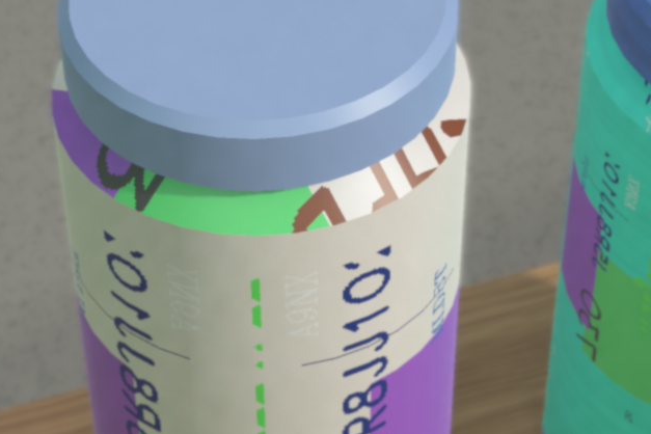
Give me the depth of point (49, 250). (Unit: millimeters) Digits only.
1774
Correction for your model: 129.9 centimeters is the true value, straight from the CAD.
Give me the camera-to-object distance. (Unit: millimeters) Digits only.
1299
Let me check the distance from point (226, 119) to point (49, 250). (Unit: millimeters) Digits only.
1087
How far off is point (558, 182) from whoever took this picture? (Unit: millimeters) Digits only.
1342
